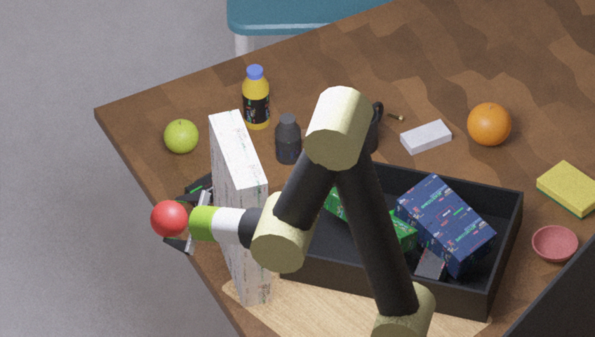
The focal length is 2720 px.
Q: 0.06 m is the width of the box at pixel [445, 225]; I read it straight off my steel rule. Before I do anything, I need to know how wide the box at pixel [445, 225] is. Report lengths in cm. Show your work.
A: Real size = 6.0 cm (your figure)
There's nothing to calculate: the width is 6.0 cm.
